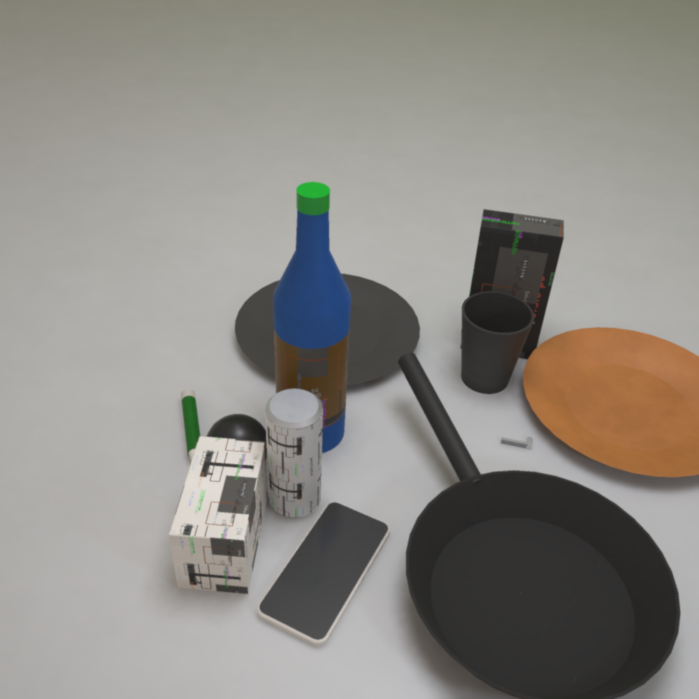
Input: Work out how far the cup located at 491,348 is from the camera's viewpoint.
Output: 88.4 cm
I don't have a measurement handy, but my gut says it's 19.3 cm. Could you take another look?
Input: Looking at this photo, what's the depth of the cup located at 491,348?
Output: 88.4 cm
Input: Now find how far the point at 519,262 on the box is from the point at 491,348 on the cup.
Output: 10.9 cm
